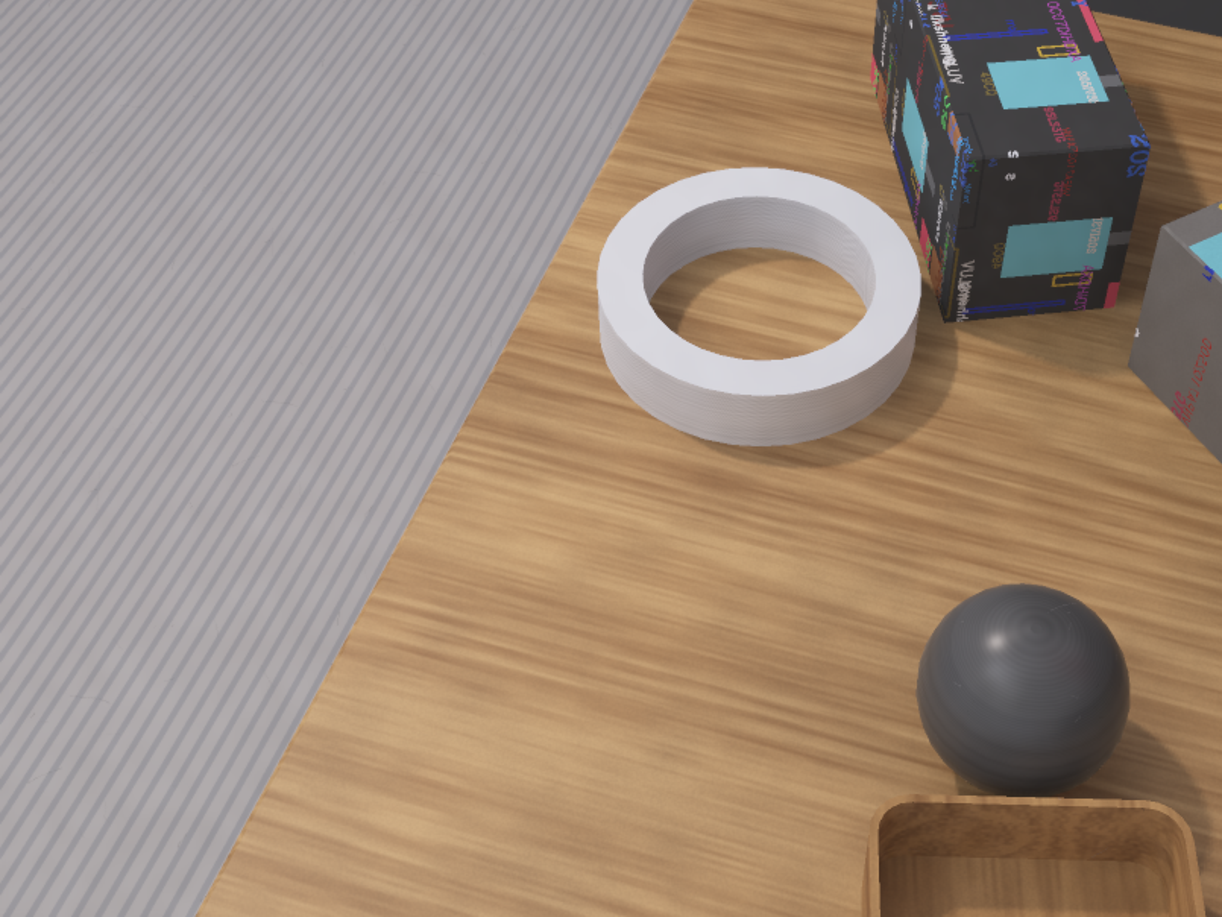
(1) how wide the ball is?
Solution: ~5.5 cm
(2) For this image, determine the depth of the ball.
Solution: ~48.9 cm
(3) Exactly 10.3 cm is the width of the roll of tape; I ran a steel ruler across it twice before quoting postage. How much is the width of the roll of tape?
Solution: 10.3 cm
